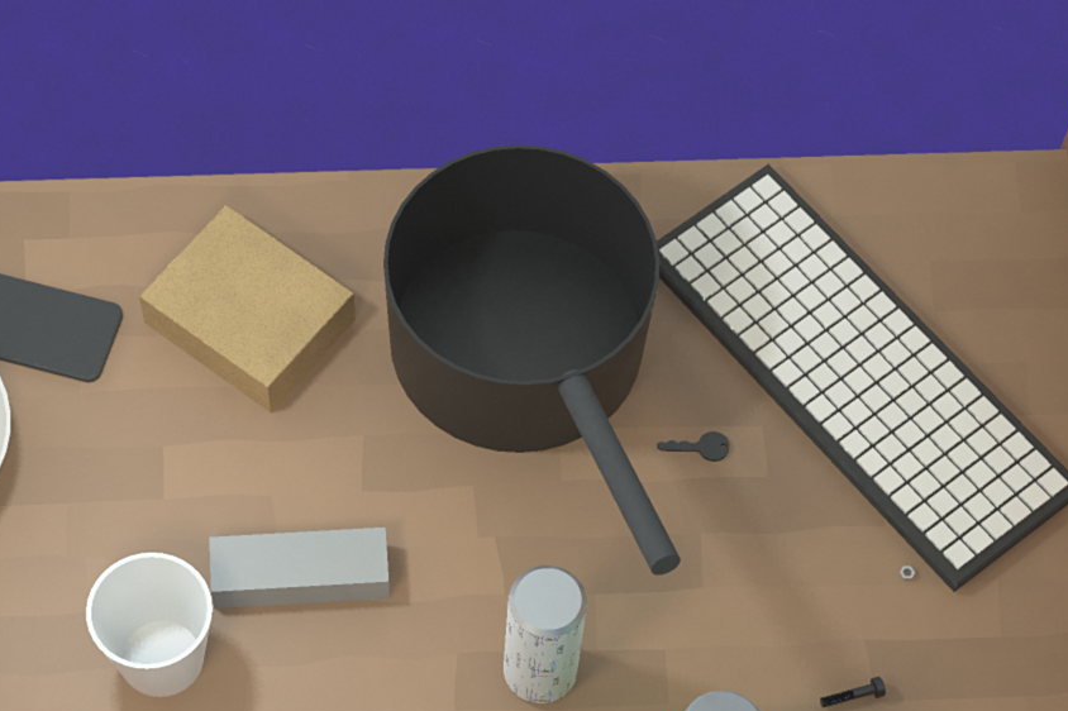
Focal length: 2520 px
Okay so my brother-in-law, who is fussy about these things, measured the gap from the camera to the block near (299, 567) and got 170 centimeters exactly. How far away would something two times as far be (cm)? 340 centimeters
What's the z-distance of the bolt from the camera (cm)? 169 centimeters
